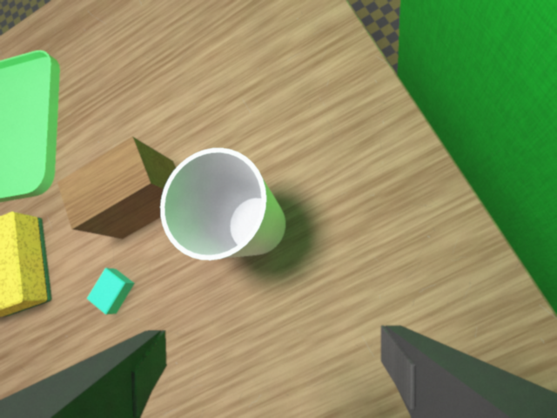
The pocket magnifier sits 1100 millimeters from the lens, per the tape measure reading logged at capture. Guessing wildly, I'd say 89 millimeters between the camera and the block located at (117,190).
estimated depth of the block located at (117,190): 360 millimeters.
